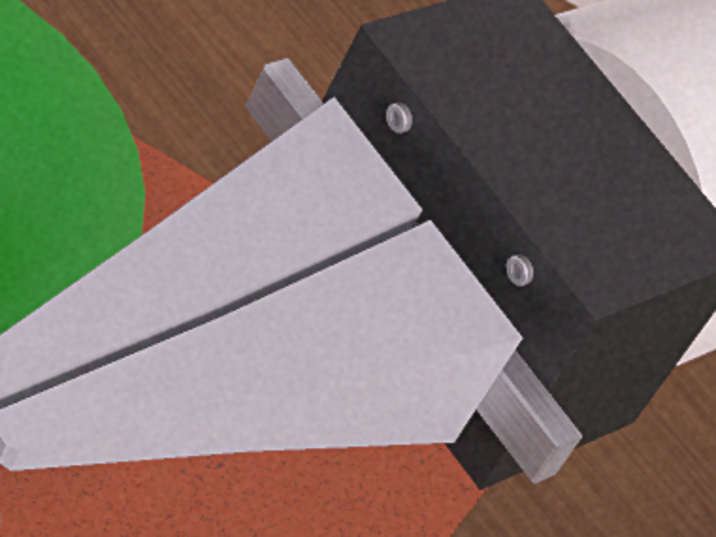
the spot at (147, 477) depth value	679 millimetres
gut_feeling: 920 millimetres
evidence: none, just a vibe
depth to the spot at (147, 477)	679 millimetres
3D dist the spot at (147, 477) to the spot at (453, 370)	264 millimetres
